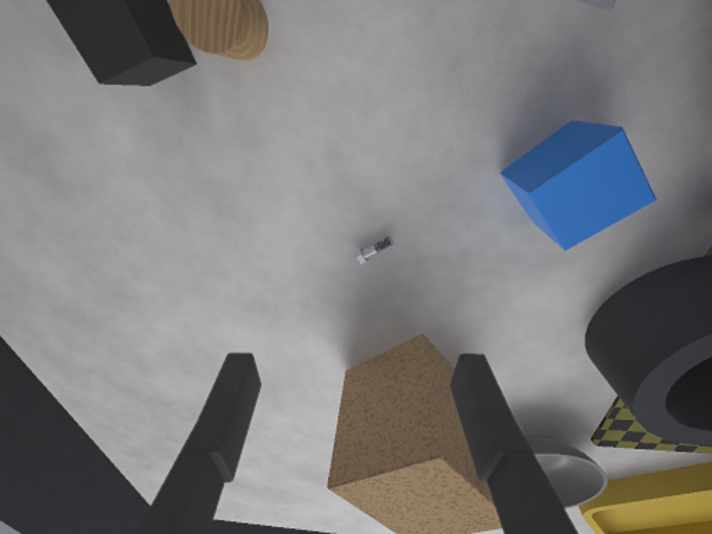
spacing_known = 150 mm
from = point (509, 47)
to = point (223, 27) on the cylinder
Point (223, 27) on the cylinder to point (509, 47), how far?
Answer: I get 150 mm.
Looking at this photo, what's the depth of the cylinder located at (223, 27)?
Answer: 139 mm.
